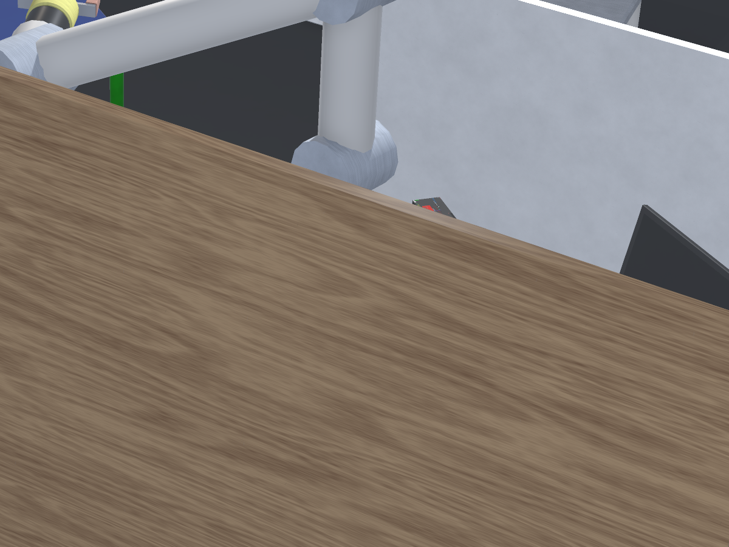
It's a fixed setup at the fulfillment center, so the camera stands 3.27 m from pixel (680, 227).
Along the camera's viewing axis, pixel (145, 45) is 2.8 m out.
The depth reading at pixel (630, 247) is 2.83 m.
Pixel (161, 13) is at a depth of 2.79 m.
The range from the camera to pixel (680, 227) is 3.27 m.
